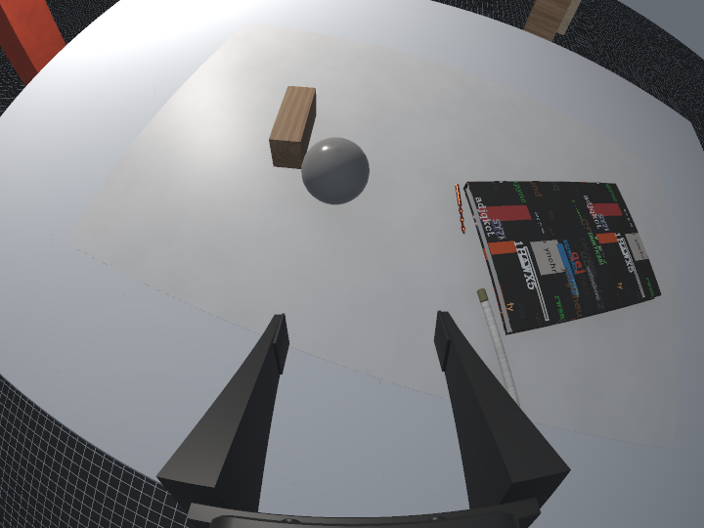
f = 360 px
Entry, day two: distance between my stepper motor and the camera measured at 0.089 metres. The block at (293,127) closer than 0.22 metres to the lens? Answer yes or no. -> no
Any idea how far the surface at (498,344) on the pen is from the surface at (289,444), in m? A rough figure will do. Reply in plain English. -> The distance from the surface at (498,344) on the pen to the surface at (289,444) is 0.17 metres.
